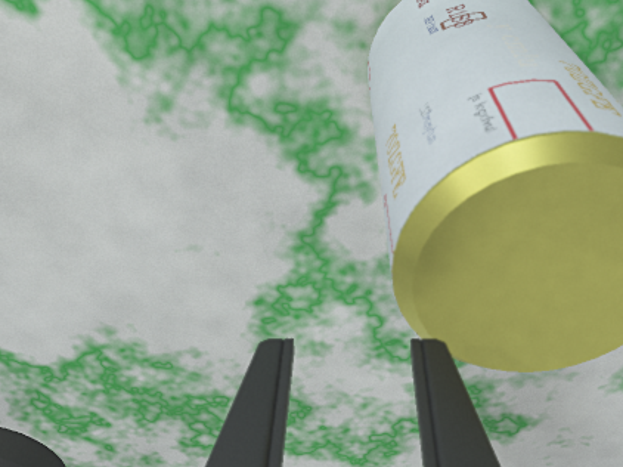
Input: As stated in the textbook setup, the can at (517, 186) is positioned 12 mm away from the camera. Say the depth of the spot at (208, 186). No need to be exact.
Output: Approximately 26 cm.
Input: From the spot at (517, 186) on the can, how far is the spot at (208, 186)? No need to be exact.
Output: Approximately 17 cm.
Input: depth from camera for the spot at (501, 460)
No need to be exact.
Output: Approximately 38 cm.
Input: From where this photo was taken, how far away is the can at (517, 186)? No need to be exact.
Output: I think there's been a mix-up: it looks like 12 cm, not 12 mm.
